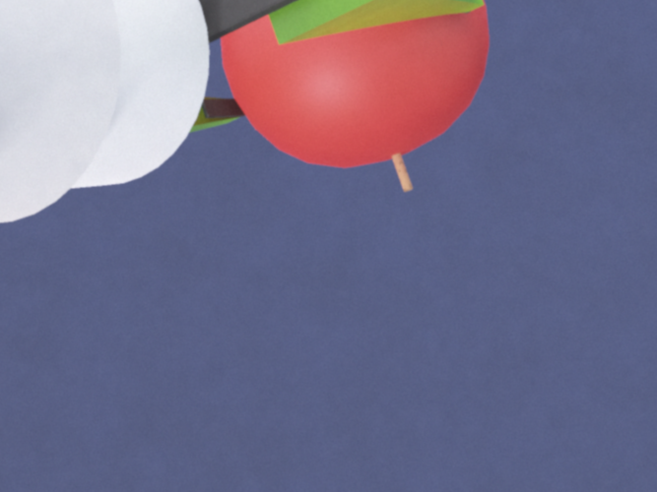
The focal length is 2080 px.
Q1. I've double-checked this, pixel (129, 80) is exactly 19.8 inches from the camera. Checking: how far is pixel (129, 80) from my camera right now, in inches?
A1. 19.8 inches.

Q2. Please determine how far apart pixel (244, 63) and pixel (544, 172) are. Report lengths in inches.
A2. 55 inches.

